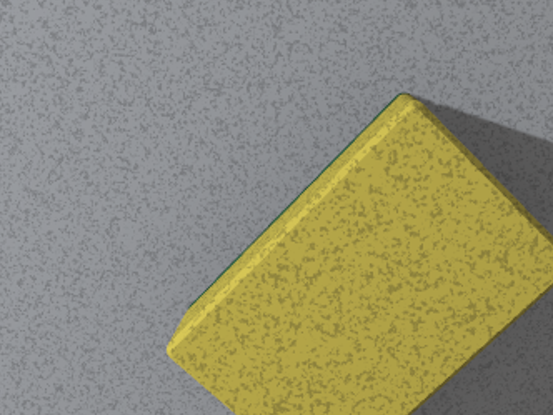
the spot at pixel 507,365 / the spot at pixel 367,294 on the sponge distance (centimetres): 8
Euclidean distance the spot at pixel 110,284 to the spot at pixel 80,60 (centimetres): 8
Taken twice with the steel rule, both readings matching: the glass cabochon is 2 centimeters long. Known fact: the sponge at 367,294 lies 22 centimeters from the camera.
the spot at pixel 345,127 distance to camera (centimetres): 25
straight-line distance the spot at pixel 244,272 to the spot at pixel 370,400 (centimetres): 6
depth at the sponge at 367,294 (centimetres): 22
